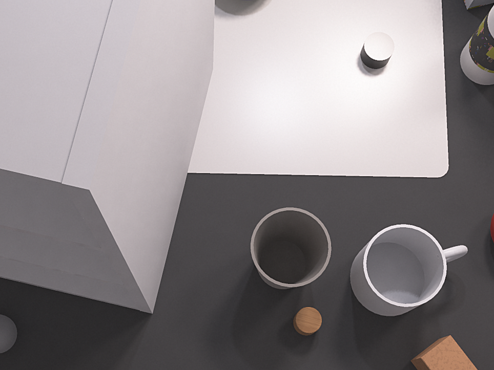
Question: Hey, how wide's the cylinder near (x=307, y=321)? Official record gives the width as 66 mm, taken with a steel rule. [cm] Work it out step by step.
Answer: Physical size = 6.6 cm (your figure)
There's nothing to calculate: the width is 6.6 cm.
